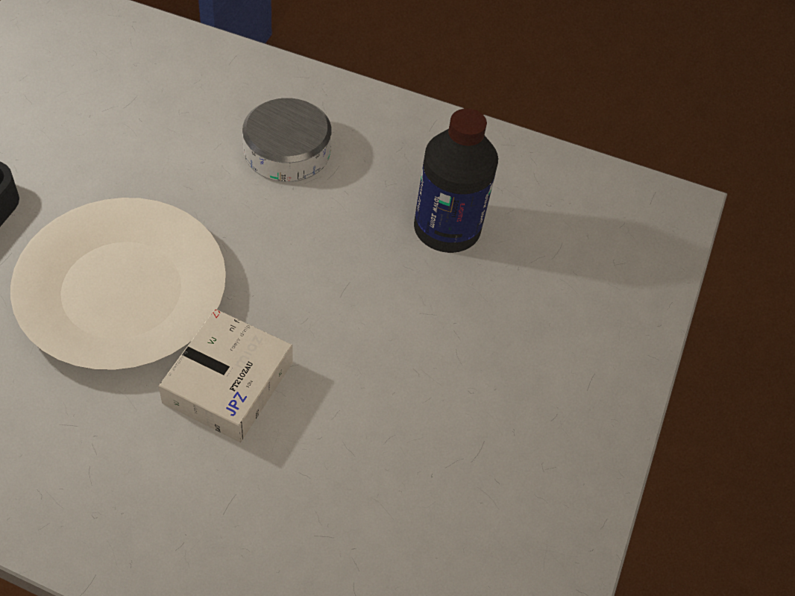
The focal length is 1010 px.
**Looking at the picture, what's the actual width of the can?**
Approximately 83 millimetres

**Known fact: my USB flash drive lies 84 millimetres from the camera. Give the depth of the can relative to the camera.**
Approximately 952 millimetres

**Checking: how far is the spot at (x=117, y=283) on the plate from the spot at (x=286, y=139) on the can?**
Approximately 209 millimetres

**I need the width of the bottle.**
Approximately 61 millimetres

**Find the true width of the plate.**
Approximately 183 millimetres

